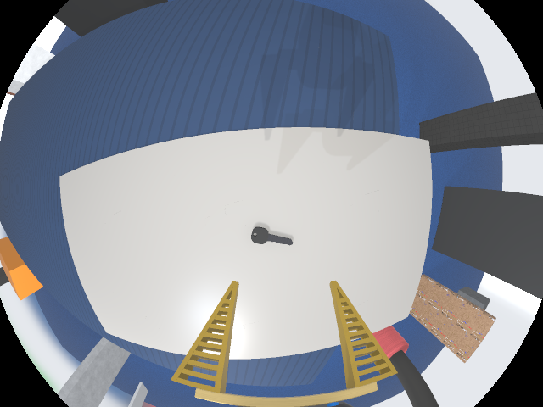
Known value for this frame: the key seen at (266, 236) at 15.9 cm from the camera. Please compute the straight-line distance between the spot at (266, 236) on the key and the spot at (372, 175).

12.4 cm

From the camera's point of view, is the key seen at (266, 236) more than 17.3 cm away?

No

